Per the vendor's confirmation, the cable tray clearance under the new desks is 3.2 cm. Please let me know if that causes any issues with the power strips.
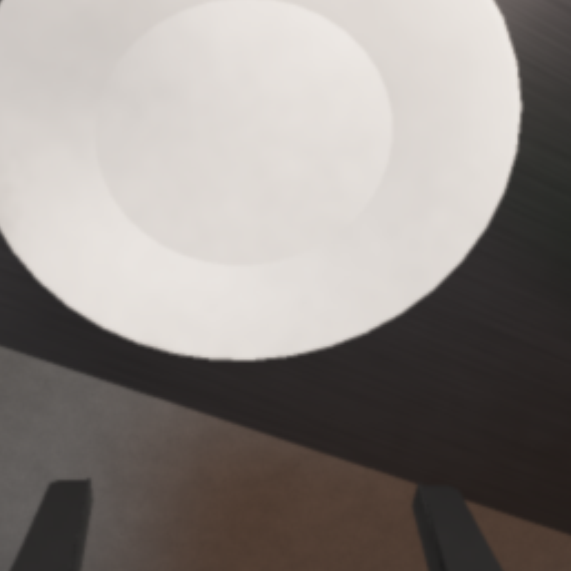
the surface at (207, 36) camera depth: 26.3 cm
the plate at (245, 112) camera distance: 28.4 cm
